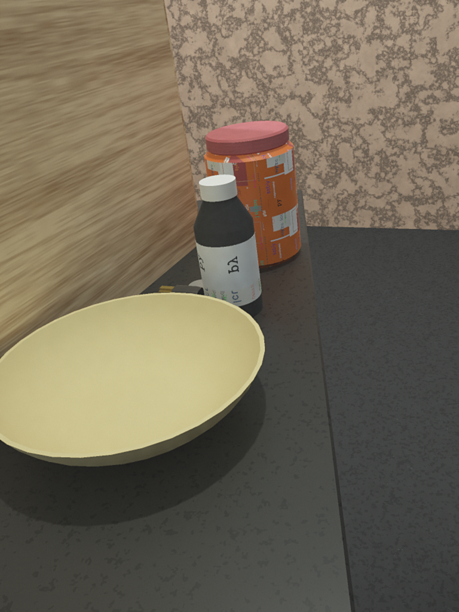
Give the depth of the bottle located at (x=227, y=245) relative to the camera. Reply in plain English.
The bottle located at (x=227, y=245) sits 46.8 cm from the camera.
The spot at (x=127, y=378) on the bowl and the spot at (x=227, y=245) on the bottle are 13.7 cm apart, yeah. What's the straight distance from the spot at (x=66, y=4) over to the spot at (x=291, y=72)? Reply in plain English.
A straight line from the spot at (x=66, y=4) to the spot at (x=291, y=72) would be 245.2 cm long.
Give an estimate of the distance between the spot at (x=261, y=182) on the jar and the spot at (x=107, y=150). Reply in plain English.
Going straight from the spot at (x=261, y=182) on the jar to the spot at (x=107, y=150) covers 14.9 cm.
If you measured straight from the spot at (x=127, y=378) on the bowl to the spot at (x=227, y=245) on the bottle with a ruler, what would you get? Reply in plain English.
Taking depth into account, the spot at (x=127, y=378) on the bowl and the spot at (x=227, y=245) on the bottle are 13.7 cm apart.
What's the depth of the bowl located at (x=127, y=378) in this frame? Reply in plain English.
The bowl located at (x=127, y=378) is at a depth of 45.3 cm.
